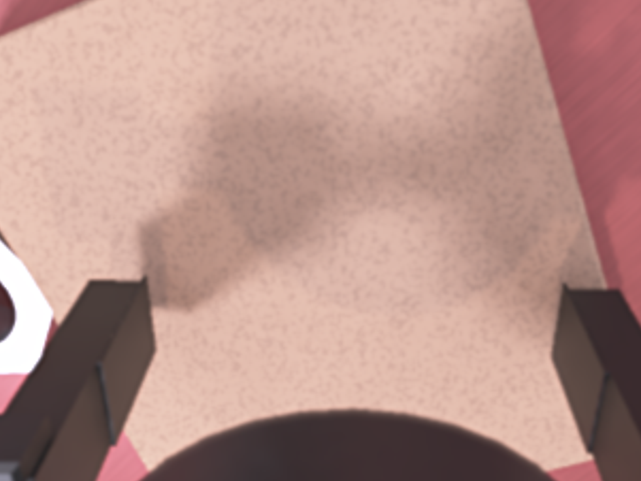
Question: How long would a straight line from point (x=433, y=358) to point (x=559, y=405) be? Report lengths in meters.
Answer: 0.031 metres

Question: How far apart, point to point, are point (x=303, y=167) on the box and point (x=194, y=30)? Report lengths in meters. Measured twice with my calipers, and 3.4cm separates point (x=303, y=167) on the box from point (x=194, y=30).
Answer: 0.034 metres

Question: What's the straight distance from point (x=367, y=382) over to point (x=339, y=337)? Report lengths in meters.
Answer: 0.014 metres

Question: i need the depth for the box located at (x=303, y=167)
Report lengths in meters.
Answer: 0.156 metres

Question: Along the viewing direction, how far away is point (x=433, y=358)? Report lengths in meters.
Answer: 0.171 metres

